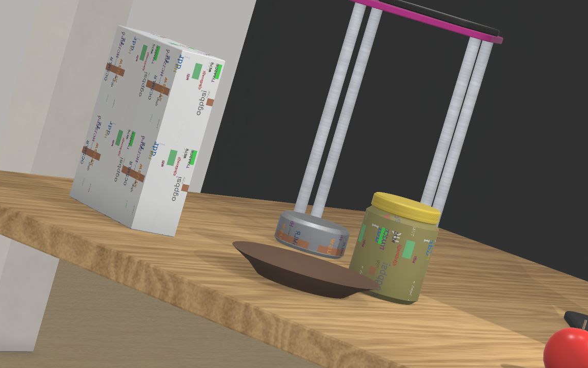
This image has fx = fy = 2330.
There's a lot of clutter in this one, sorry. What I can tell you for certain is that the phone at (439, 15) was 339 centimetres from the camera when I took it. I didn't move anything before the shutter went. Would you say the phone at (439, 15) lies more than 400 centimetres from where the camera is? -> No.
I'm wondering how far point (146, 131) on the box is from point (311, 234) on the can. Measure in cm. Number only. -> 37
